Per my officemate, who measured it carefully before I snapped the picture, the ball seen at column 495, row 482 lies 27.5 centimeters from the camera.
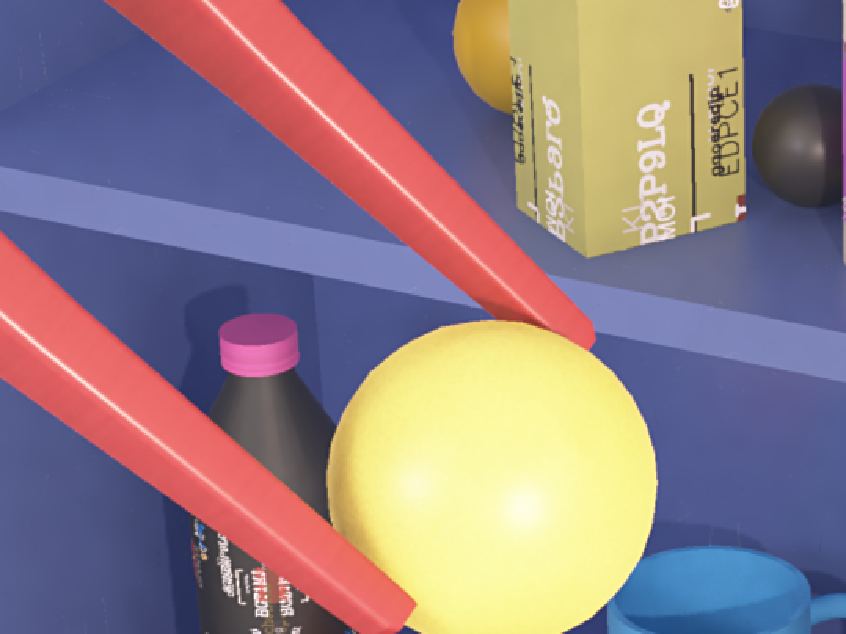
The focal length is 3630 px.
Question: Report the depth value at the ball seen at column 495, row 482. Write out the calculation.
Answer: Depth = 27.5 cm (given)
There's nothing to calculate: the depth is 27.5 cm.
